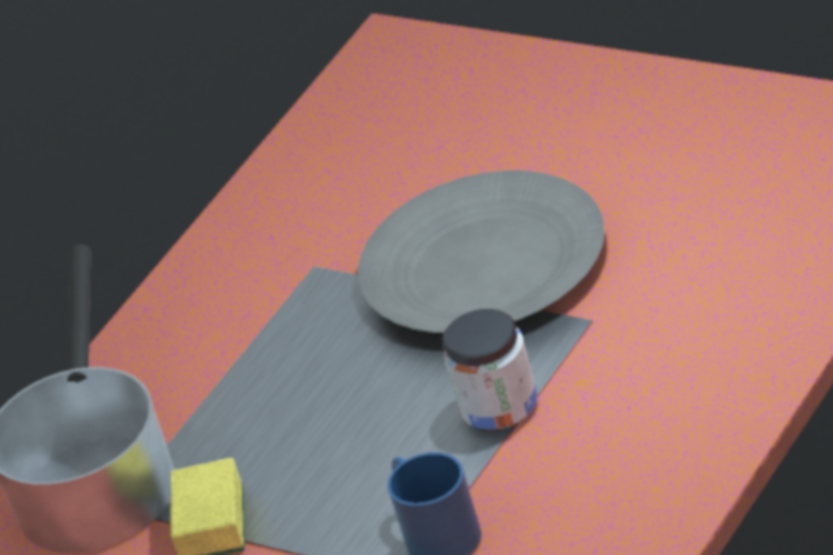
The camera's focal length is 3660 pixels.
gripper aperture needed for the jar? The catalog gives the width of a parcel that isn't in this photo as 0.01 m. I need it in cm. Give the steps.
Distance from the camera ≈ 353.3 cm
Opposite edges: (451, 379), (526, 358)
Size in the image = √((526 - 451)² + (379 - 358)²) = 78 px
True size = distance from the camera · size in the image / focal length = 353.3 · 78 / 3660 = 7.5 cm
